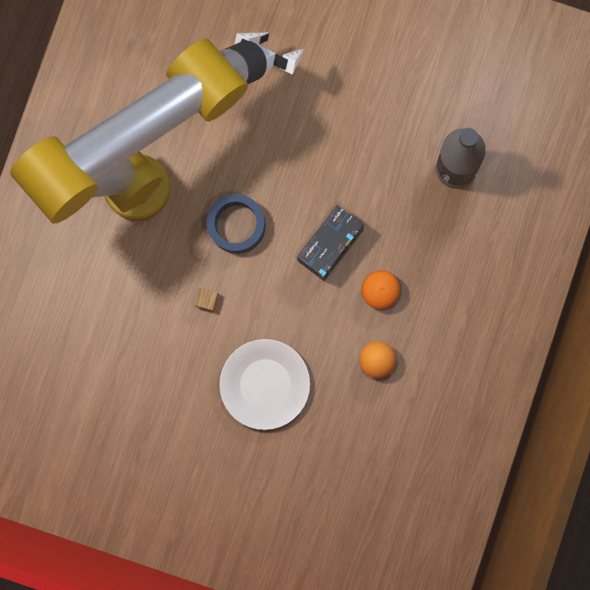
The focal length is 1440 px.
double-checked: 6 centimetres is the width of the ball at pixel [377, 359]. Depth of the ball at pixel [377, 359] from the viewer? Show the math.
Real size = 6.0 cm (given)
Opposite edges: (359, 359), (395, 359)
Size in the image = 395 − 359 = 36 px
Distance = focal length × real size ÷ size in the image = 1440 × 6.0 ÷ 36 = 240.0 cm
